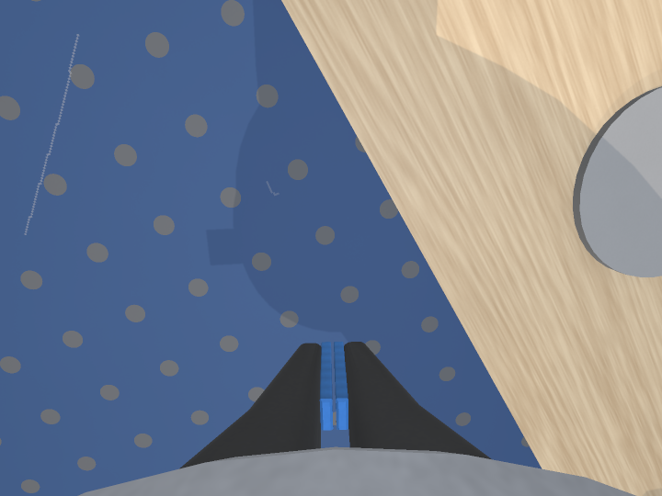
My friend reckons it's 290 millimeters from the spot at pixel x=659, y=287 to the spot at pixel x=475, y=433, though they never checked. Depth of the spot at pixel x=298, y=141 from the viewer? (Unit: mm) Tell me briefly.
About 134 millimeters from the camera.
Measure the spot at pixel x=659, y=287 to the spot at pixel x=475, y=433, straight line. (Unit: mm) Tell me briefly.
Around 119 millimeters, point to point.
